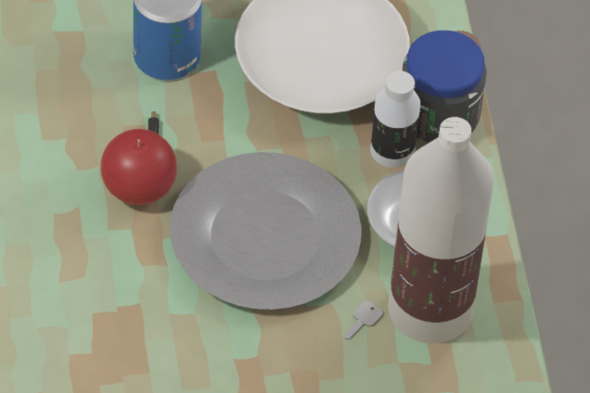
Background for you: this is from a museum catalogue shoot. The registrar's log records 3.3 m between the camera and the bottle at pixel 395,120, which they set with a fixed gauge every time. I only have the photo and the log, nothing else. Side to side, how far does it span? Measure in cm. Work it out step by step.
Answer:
Distance = 330.0 cm, as given
Edge pixels: (374, 117), (417, 121)
Size in pixels = √((417 − 374)² + (121 − 117)²) = 43 px
Focal length ≈ 3110 px
Physical size = distance × size in pixels ÷ focal length = 330.0 × 43 ÷ 3110 = 4.6 cm
